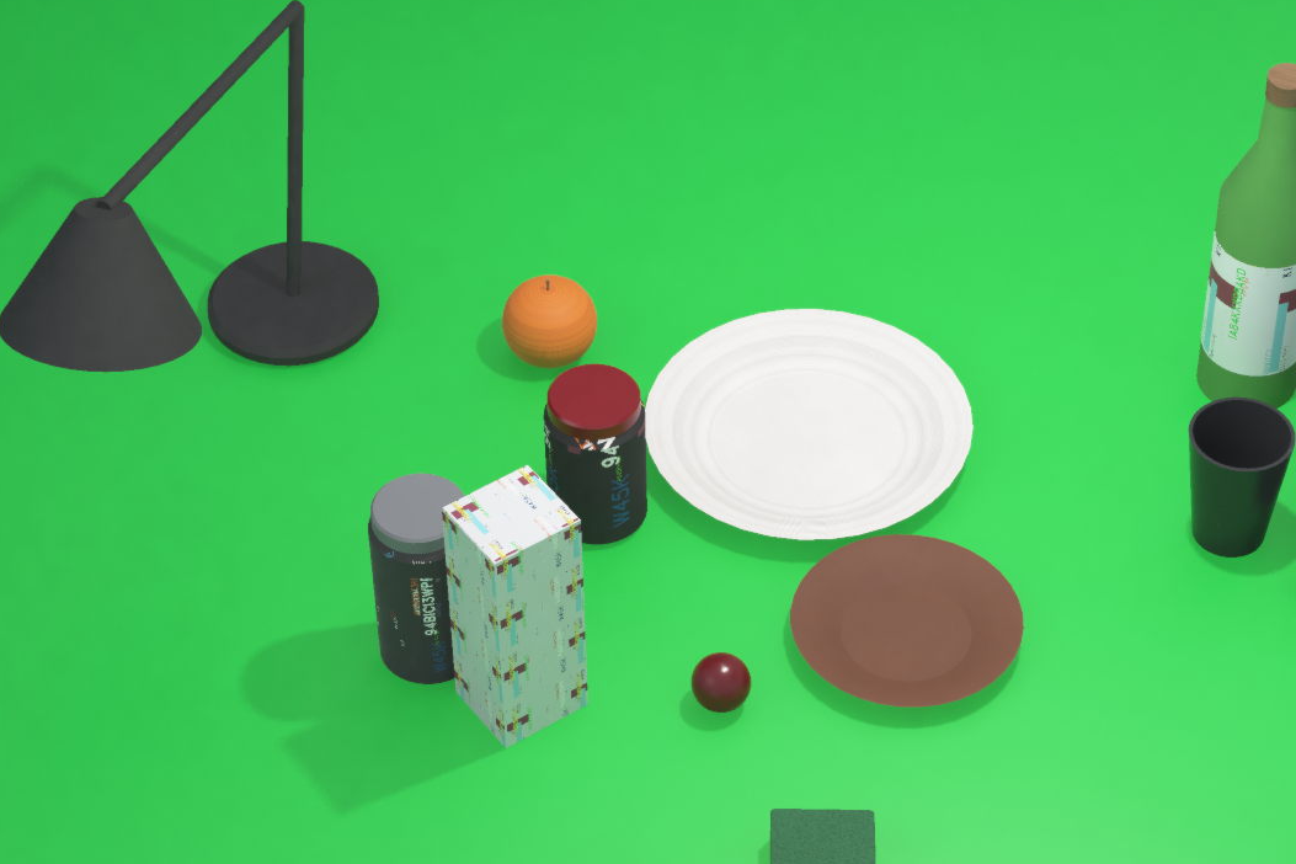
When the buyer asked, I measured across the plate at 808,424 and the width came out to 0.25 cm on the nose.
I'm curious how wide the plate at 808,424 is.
Roughly 0.25 m. The 0.25 cm figure must have the wrong number or unit.
